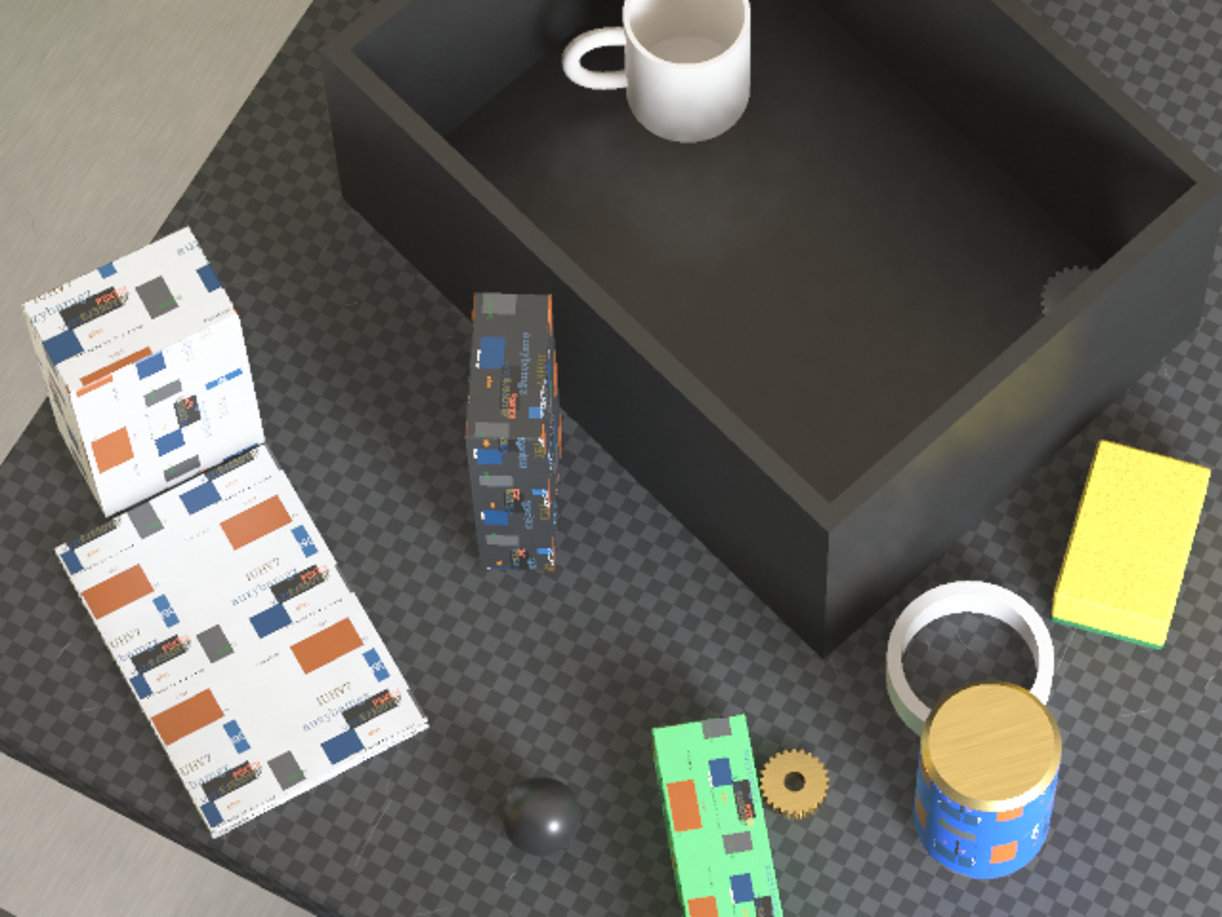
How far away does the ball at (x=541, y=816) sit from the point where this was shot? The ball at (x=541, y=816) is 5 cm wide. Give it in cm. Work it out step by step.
True span = 5.0 cm (from the question)
Edge pixels: (503, 815), (579, 815)
Span in pixels = 579 − 503 = 76 px
Focal length ≈ 4660 px
Depth = focal length × true span / span in pixels = 4660 × 5.0 / 76 = 306.6 cm
